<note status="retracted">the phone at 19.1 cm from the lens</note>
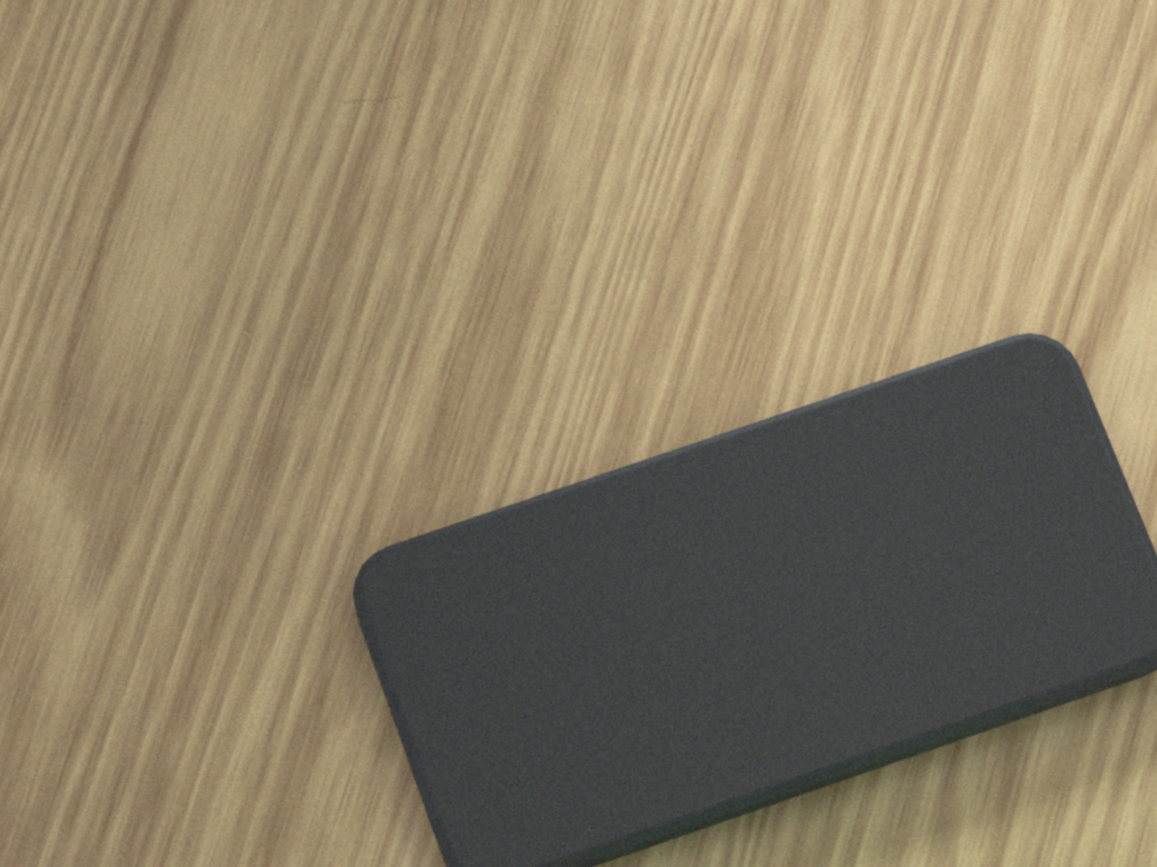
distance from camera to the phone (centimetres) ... 87
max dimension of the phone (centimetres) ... 14.3
